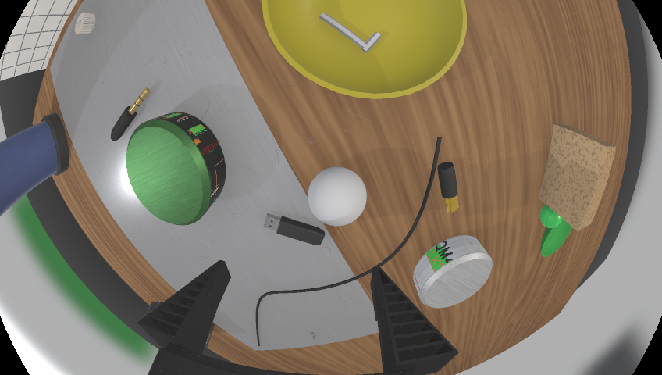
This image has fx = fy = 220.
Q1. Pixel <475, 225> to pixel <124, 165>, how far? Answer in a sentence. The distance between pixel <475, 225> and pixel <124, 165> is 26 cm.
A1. The vector from pixel <475, 225> to pixel <124, 165> has a length of 26 cm.

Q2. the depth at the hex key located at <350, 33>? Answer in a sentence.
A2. In camera coordinates, the hex key located at <350, 33> has a depth of 8 cm.

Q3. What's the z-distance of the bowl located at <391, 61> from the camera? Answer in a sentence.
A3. The distance from the camera to the bowl located at <391, 61> is 8.6 cm.

